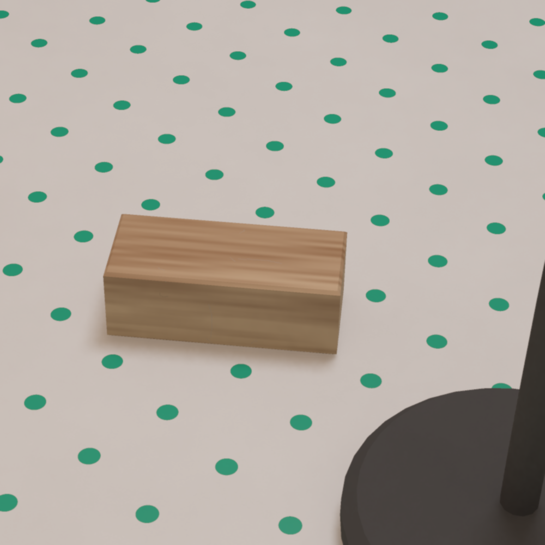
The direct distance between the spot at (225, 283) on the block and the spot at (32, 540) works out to 12.1 cm.
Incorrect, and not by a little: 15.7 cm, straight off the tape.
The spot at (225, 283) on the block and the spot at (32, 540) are 15.7 cm apart.
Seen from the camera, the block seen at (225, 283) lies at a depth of 75.2 cm.
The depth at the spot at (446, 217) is 86.2 cm.
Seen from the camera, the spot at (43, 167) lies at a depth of 89.2 cm.
